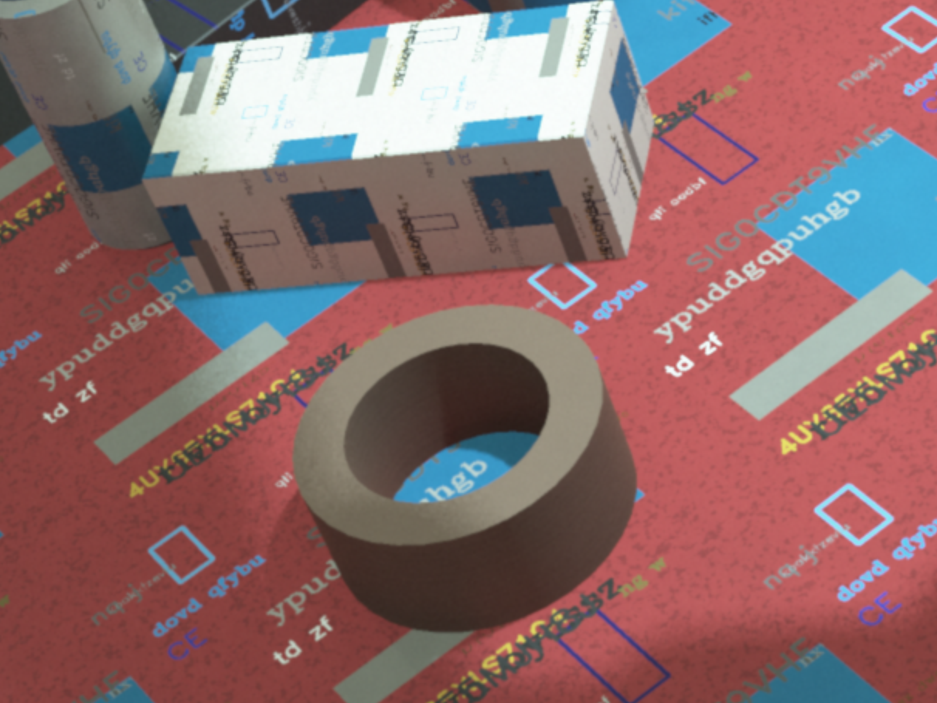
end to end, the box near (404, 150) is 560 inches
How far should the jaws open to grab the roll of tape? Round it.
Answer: 4 inches
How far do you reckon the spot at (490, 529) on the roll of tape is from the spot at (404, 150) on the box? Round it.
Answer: 7 inches
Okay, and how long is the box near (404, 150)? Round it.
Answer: That 560 inches doesn't fit this picture. I'd estimate 8 inches.
